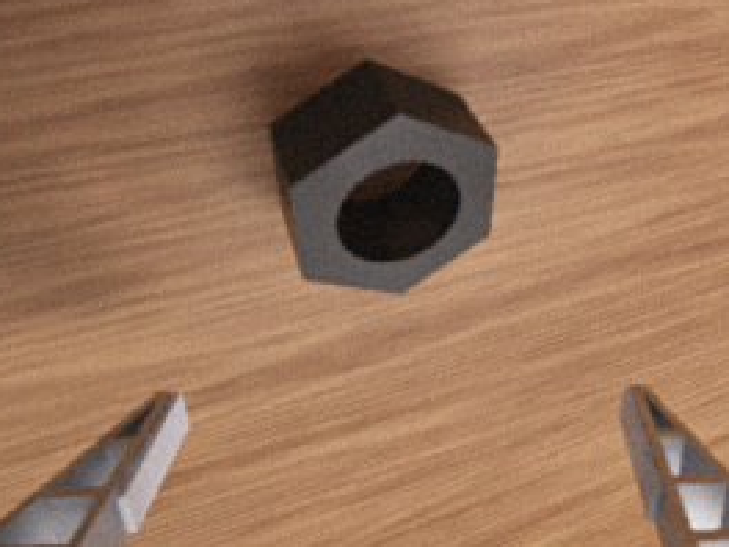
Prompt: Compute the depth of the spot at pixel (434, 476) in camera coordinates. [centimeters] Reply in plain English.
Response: The depth of the spot at pixel (434, 476) is 20.7 cm.

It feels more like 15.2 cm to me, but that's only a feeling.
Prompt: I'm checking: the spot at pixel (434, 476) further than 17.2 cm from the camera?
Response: Yes.

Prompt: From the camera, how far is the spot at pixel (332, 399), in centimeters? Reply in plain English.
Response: Seen from the camera, the spot at pixel (332, 399) lies at a depth of 16.6 cm.

